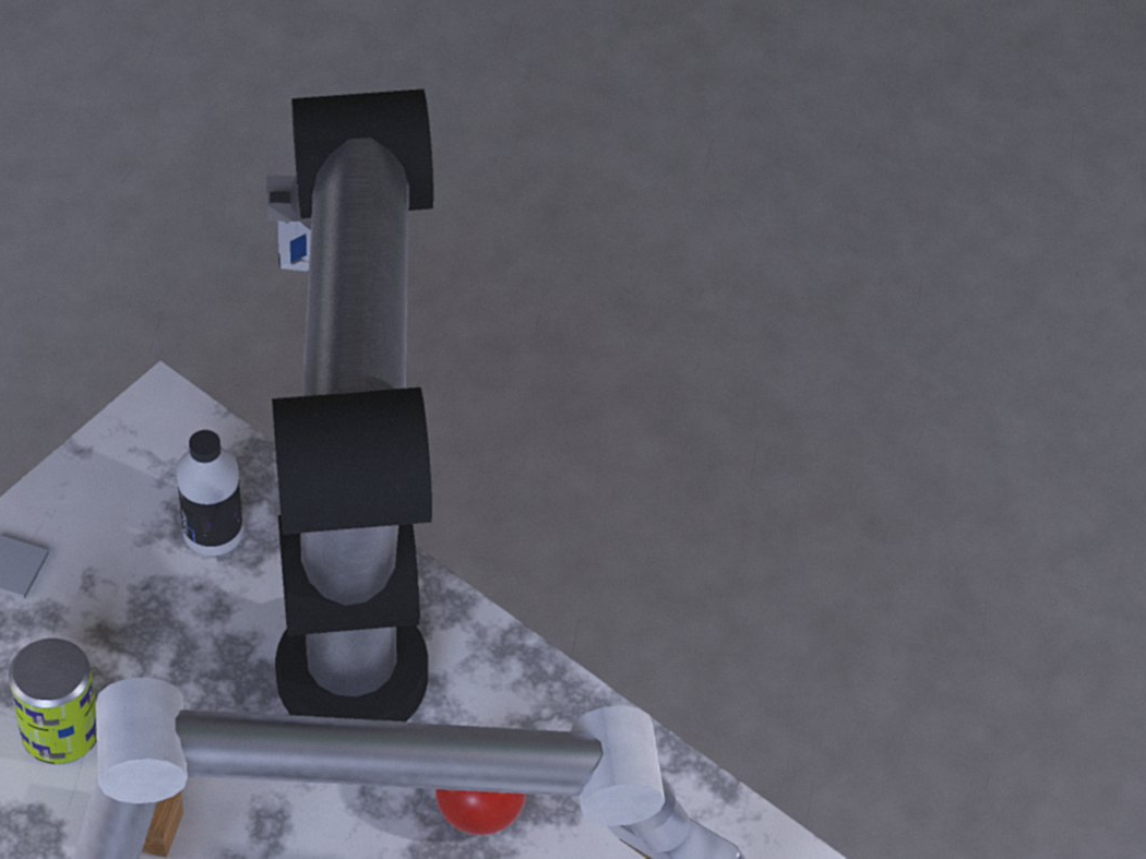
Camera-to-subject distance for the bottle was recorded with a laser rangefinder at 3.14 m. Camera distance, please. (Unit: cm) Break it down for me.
Distance = 314.0 cm (your figure)
Answer: 314.0 cm
